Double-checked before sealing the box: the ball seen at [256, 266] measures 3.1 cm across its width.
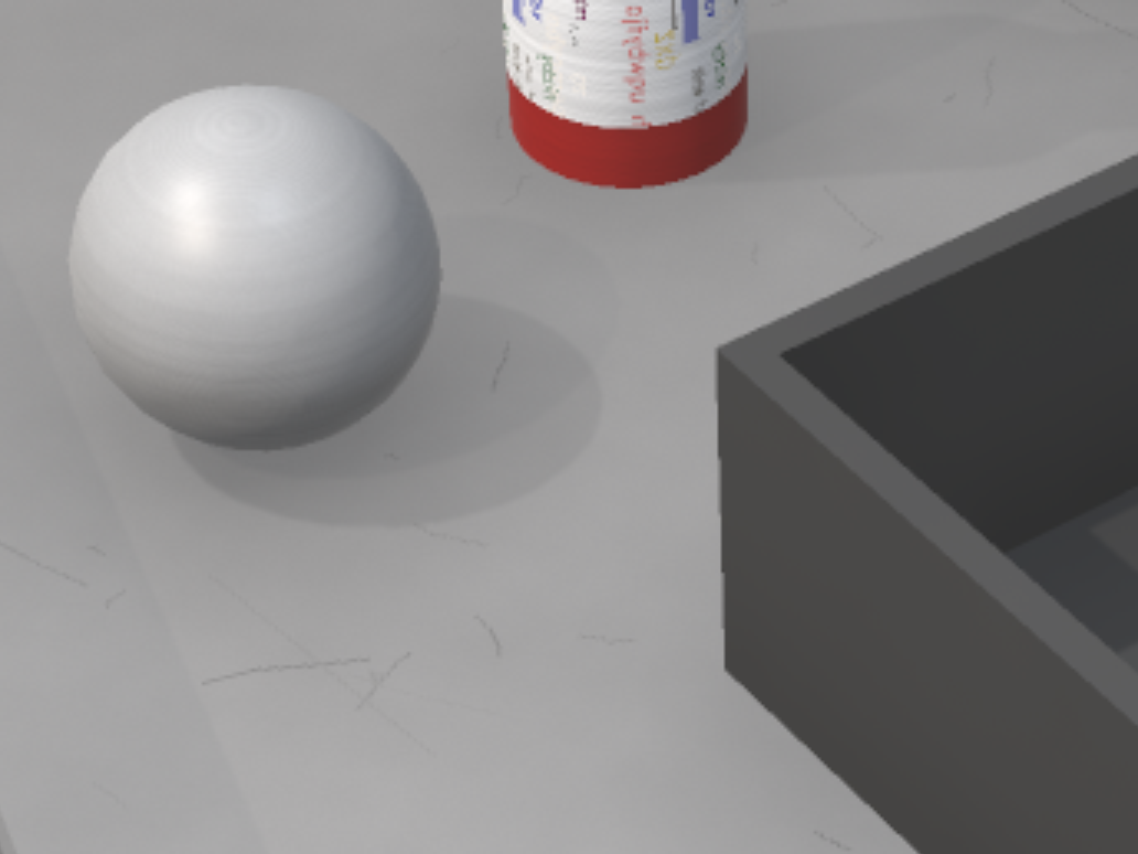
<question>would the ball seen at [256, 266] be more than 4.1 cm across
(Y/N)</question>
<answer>N</answer>
